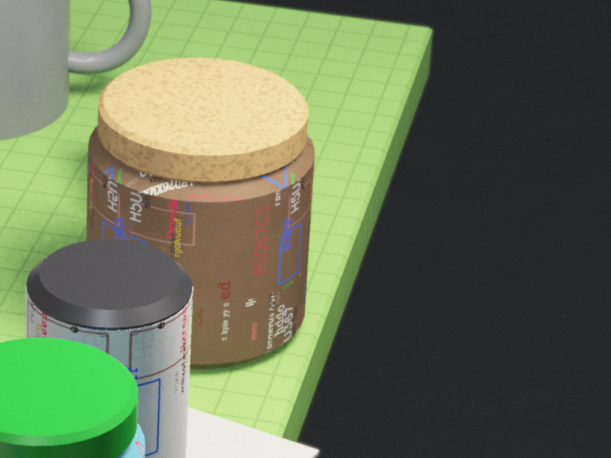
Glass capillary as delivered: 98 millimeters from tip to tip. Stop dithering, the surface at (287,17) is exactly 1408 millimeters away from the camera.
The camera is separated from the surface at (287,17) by 1408 millimeters.
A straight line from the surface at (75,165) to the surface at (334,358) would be 1513 millimeters long.
